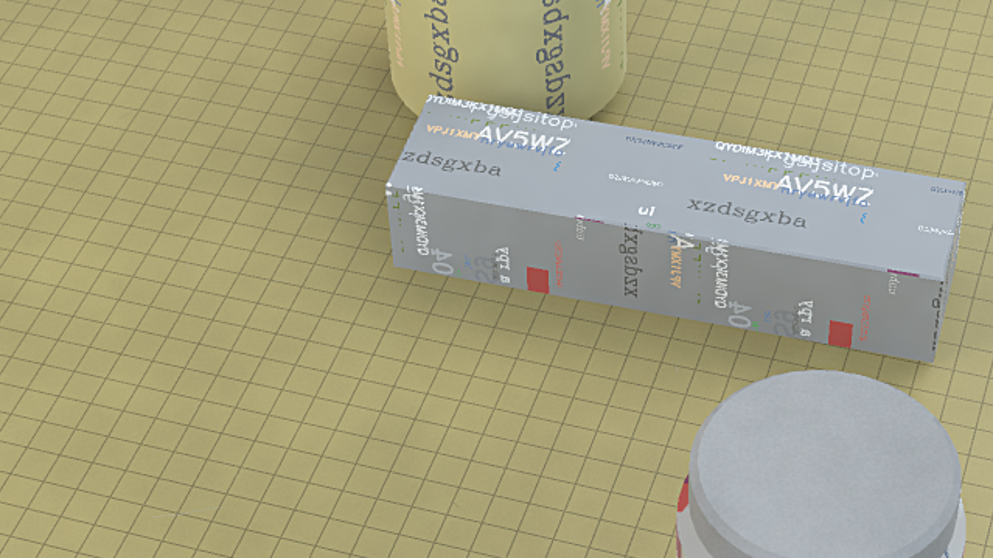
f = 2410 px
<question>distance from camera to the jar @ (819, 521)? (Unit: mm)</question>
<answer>approx. 548 mm</answer>
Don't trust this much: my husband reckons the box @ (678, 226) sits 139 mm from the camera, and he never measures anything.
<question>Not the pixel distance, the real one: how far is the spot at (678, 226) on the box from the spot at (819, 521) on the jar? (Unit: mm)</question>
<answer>approx. 230 mm</answer>
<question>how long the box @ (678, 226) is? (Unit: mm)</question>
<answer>approx. 184 mm</answer>
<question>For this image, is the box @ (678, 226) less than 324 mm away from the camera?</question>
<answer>no</answer>
